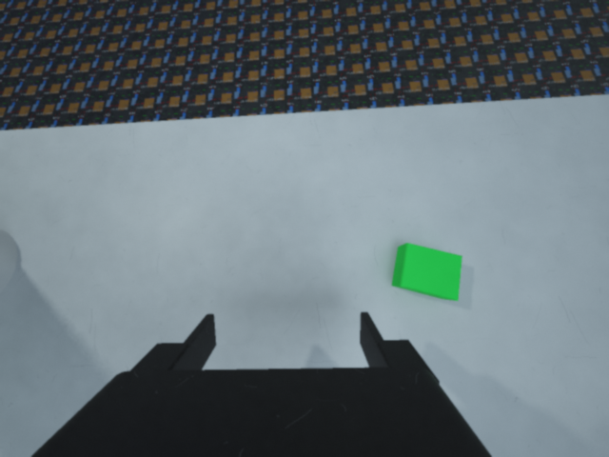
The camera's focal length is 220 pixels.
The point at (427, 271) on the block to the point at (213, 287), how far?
19.7 cm
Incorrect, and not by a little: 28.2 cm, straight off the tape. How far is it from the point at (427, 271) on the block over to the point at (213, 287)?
28.2 cm
